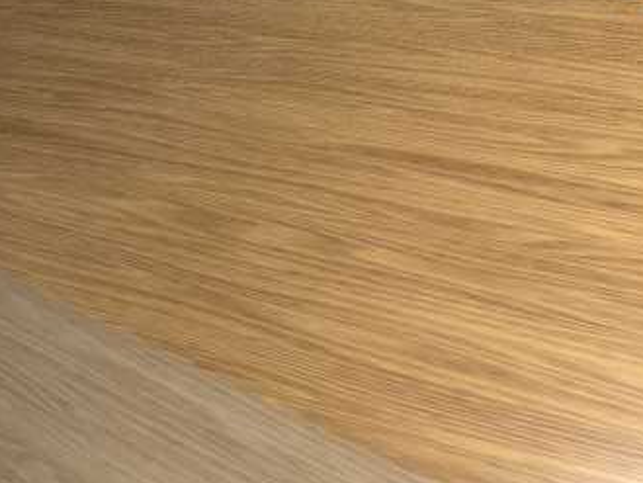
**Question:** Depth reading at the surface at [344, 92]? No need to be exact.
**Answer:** approximately 21 inches

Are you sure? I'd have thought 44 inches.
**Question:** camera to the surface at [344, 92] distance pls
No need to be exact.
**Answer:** approximately 21 inches

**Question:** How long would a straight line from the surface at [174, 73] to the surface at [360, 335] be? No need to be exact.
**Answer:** approximately 11 inches

